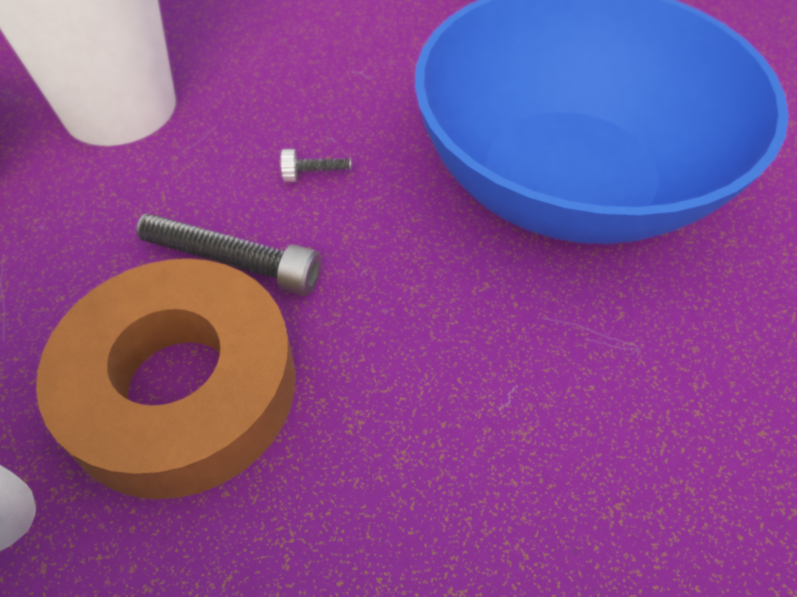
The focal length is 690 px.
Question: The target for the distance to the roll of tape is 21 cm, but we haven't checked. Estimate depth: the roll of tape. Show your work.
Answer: Physical size ≈ 6.8 cm
Edges: (47, 428), (286, 332)
Size in the image = √((286 − 47)² + (428 − 332)²) = 258 px
Distance from the camera = focal length × physical size ÷ size in the image = 690 × 6.8 ÷ 258 = 18.2 cm
